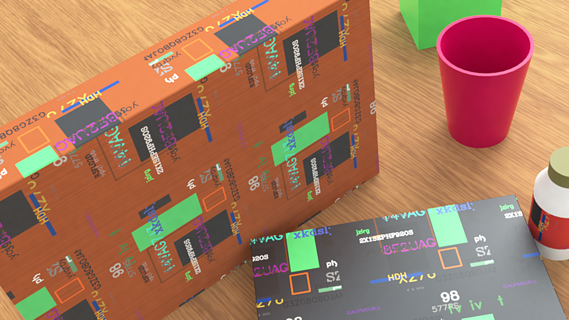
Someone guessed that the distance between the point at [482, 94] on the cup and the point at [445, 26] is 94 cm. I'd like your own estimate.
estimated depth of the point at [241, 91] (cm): 52.8
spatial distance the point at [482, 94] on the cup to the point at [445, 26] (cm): 16.6
